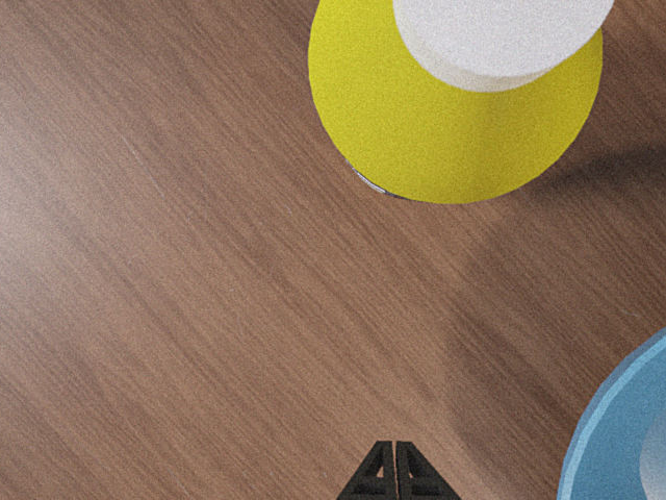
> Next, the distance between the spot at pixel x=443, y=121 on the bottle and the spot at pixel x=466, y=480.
About 221 millimetres.
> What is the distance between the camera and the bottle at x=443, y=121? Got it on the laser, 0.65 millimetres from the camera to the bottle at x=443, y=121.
Roughly 118 millimetres. The 0.65 millimetres figure must have the wrong number or unit.
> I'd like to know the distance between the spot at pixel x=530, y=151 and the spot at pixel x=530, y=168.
Straight line: 8 millimetres.
